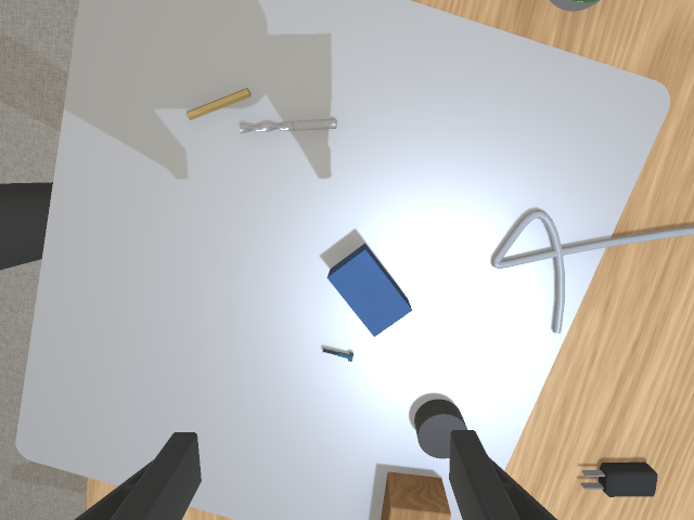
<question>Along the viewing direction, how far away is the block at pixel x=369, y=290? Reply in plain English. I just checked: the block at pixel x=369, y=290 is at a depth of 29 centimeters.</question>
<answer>29 centimeters.</answer>
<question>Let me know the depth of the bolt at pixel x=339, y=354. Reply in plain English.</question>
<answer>It's 32.5 centimeters away.</answer>
